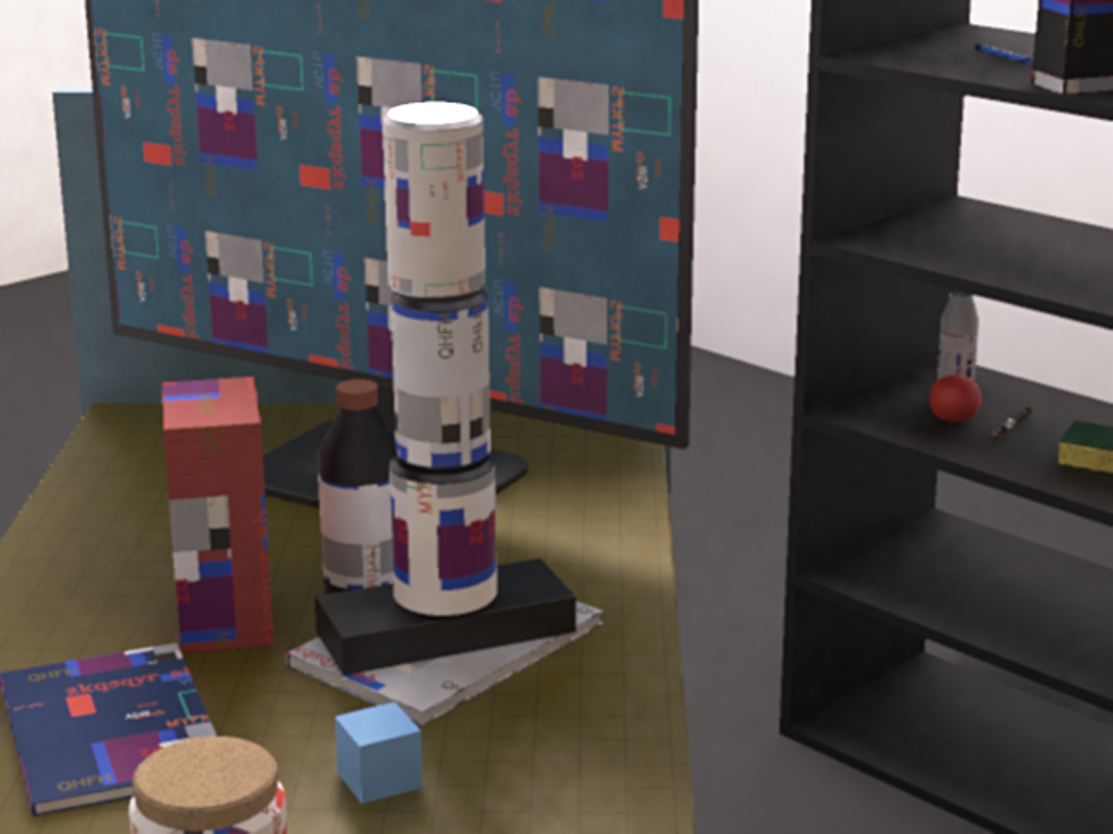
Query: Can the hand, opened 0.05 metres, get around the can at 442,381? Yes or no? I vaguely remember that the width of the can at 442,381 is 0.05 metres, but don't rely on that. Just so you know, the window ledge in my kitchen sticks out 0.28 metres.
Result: no
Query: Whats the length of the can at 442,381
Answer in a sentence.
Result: That's around 0.12 metres.
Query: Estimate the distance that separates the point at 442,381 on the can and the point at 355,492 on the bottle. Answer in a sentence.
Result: It comes to 0.17 metres.
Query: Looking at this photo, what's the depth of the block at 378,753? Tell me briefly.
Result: Close to 1.26 metres.
